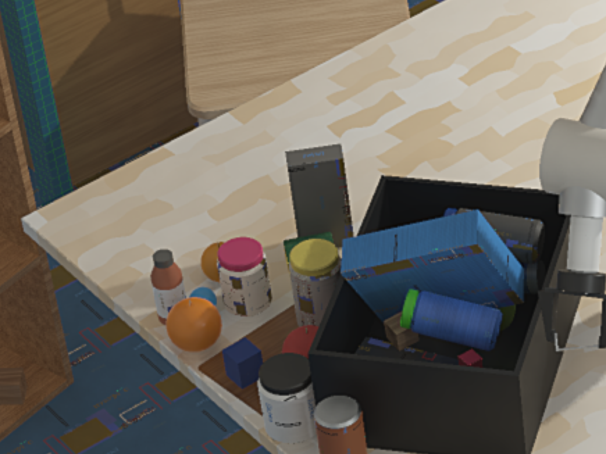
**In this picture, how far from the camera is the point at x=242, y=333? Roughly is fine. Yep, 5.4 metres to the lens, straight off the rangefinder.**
5.4 metres

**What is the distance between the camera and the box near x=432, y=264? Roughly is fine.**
5.1 metres

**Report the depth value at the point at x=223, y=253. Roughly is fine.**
5.4 metres

